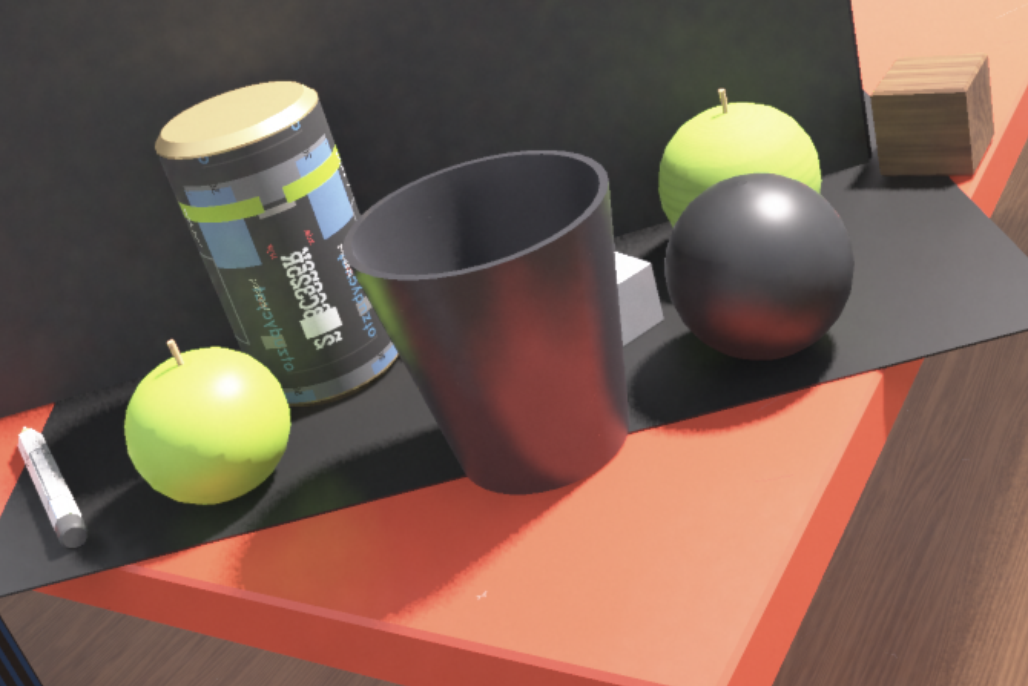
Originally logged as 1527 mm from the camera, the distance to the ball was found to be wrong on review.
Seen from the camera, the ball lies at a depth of 435 mm.
